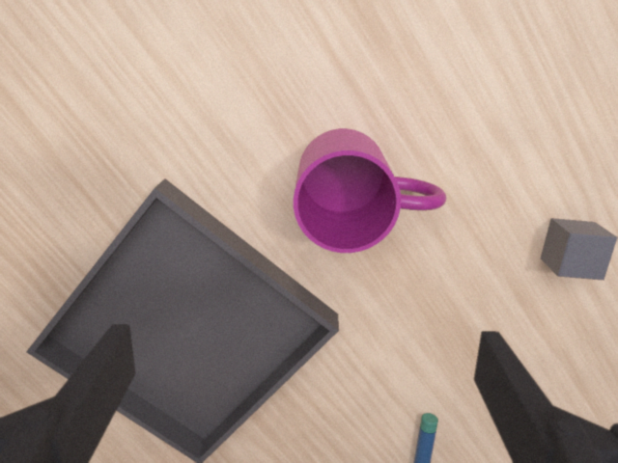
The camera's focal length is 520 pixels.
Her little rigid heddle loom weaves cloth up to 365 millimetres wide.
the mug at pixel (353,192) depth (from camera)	404 millimetres
